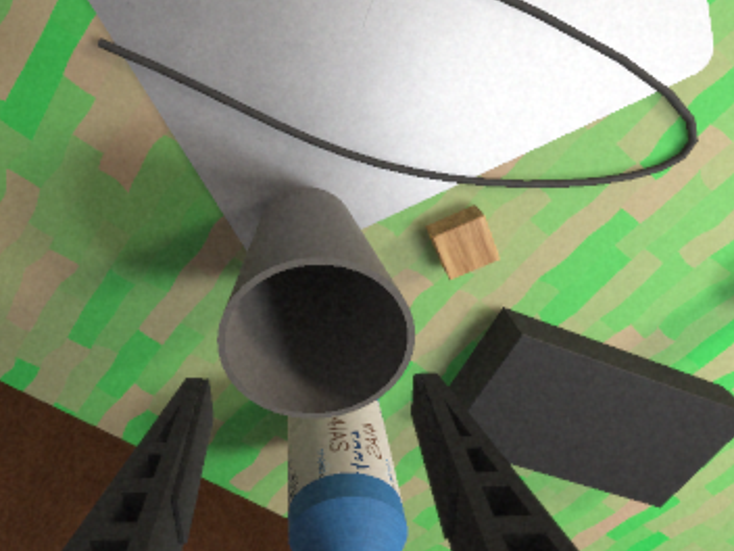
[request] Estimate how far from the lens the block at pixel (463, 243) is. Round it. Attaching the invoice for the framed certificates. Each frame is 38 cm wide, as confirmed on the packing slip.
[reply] 30 cm
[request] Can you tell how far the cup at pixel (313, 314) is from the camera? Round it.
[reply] 28 cm
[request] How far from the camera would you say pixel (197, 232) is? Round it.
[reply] 29 cm
